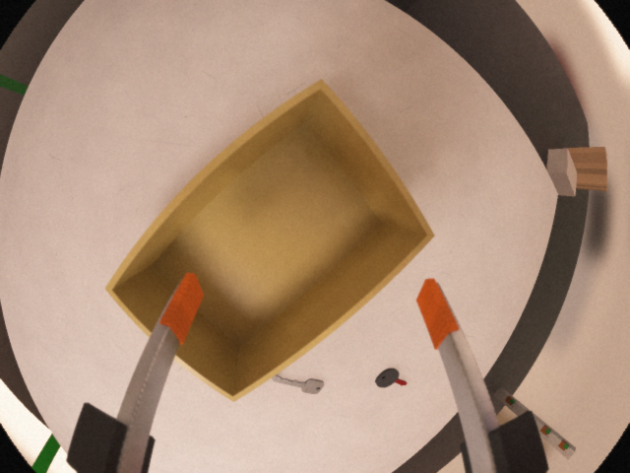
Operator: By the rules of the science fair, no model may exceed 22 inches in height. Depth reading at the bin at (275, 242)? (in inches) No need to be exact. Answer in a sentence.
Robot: Its depth is about 6 inches.
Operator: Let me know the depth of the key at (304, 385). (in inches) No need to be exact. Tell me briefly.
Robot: About 7 inches from the camera.
